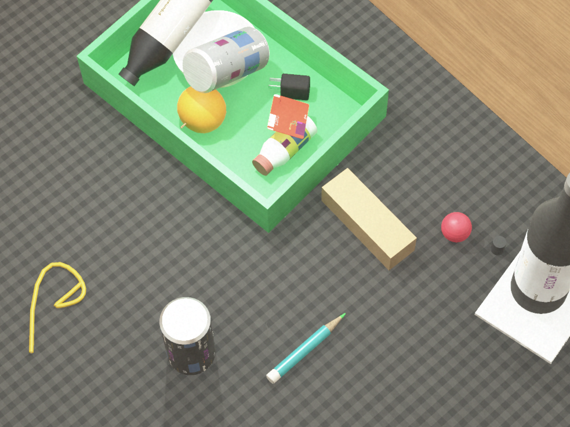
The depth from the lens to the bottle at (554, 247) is 163 centimetres.
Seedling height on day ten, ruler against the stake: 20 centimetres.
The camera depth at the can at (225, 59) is 191 centimetres.
